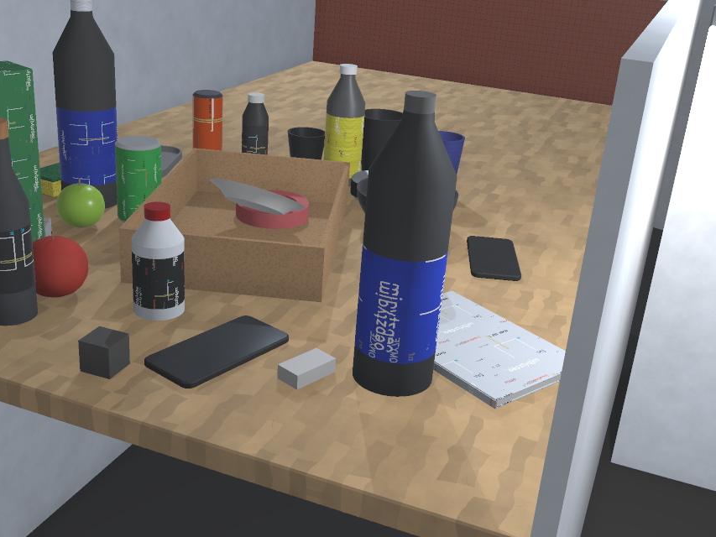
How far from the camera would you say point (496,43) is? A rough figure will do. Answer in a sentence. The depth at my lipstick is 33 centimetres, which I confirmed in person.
It's roughly 243 centimetres from the lens.
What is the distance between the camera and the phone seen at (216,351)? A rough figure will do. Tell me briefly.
About 96 centimetres from the camera.
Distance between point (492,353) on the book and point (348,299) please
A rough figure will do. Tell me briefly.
~22 centimetres
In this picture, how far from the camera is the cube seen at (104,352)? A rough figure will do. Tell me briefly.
Somewhere near 90 centimetres.
